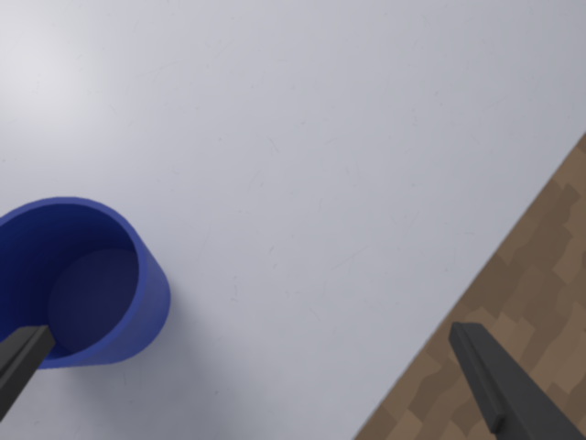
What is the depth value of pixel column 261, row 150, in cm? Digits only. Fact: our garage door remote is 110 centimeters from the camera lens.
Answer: 26.7
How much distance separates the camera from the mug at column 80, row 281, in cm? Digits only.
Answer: 21.7
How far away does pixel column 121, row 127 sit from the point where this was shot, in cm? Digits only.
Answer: 25.5
